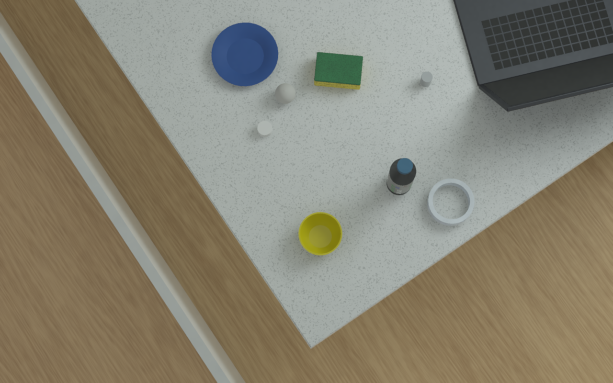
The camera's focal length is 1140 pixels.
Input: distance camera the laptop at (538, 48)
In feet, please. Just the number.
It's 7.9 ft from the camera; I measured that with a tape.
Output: 7.9
